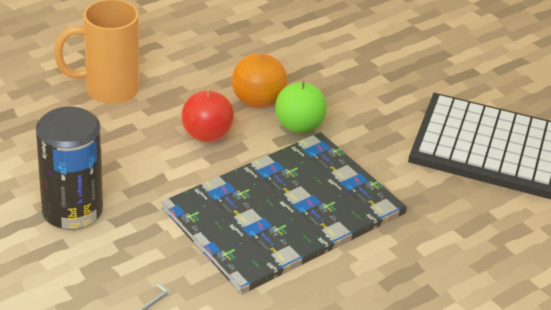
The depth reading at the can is 1.23 metres.
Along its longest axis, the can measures 0.13 metres.
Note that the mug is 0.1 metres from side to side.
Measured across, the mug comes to 0.1 metres.
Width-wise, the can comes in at 0.06 metres.
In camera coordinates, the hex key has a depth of 1.21 metres.
